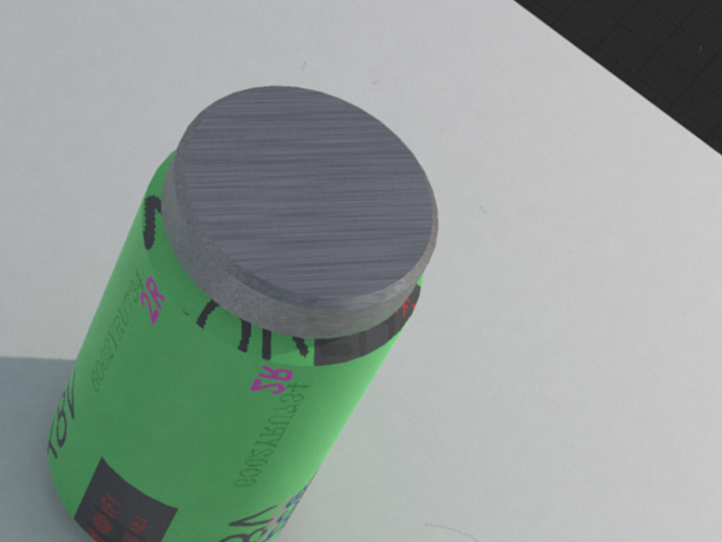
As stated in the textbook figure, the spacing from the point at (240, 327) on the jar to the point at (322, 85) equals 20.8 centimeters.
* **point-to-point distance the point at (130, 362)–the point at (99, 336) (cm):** 1.8
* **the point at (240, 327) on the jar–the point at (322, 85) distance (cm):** 20.8
